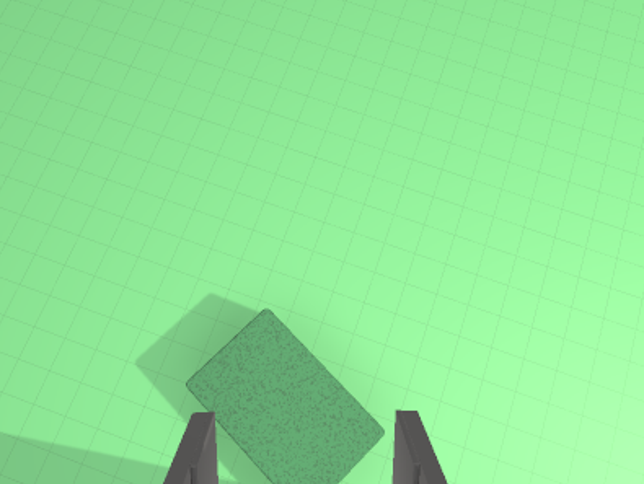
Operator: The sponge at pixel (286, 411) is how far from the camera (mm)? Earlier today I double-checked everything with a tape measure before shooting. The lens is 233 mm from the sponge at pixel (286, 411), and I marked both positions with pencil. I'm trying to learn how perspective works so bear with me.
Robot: 233 mm.
